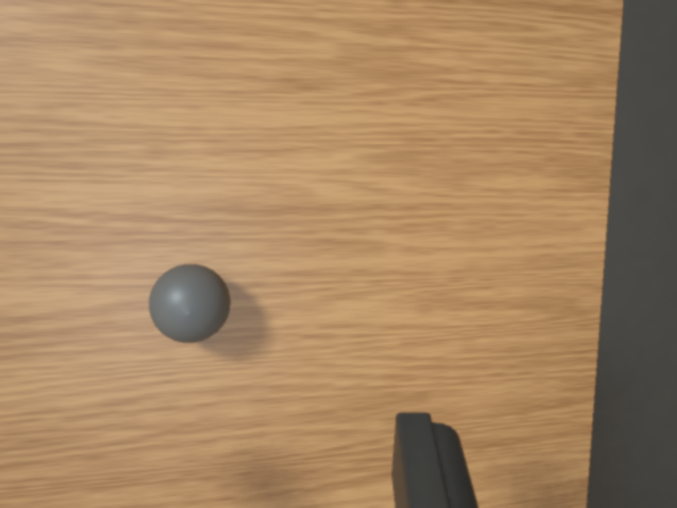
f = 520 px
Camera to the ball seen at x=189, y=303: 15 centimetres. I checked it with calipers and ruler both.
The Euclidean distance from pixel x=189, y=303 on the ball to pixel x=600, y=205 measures 16 centimetres.
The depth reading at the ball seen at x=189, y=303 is 15 centimetres.
